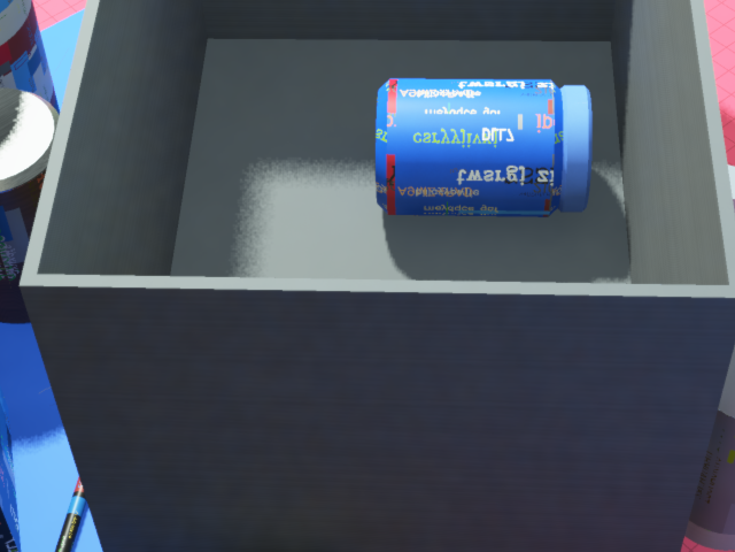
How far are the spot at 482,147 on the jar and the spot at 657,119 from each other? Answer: 10.4 cm.
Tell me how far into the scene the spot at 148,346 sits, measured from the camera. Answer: 58.5 cm.
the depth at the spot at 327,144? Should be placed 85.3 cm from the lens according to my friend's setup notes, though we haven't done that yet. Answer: 90.3 cm.
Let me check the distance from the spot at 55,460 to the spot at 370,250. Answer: 20.6 cm.
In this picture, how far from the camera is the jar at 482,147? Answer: 81 cm.
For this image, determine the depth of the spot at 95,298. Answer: 56.3 cm.
